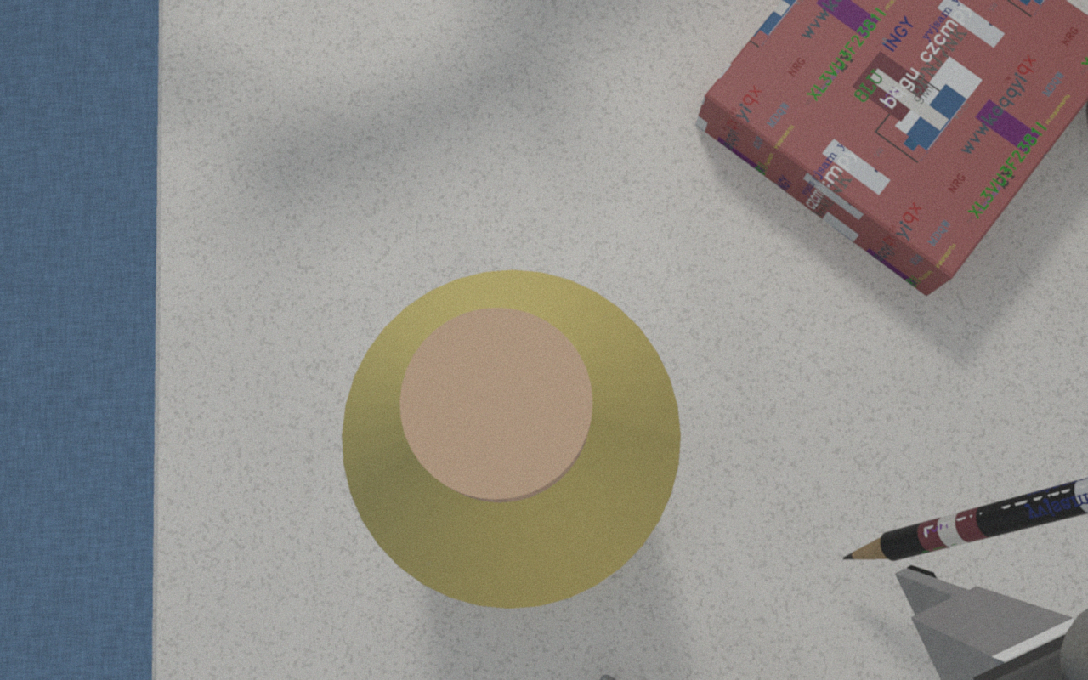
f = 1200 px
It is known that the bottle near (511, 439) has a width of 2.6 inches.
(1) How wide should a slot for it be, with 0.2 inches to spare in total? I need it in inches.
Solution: 2.8 inches
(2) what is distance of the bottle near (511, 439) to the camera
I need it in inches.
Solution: 7.3 inches
